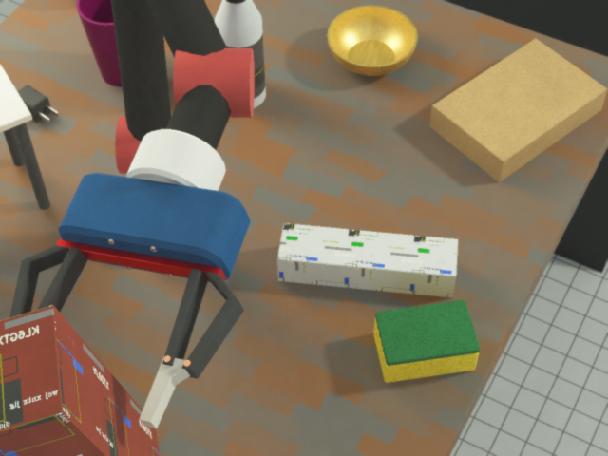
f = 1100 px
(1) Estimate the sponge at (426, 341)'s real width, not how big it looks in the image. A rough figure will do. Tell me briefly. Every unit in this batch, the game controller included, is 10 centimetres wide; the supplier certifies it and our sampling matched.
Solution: That'd be about 9 centimetres.
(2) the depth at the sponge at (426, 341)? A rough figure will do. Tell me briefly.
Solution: 103 centimetres, roughly.
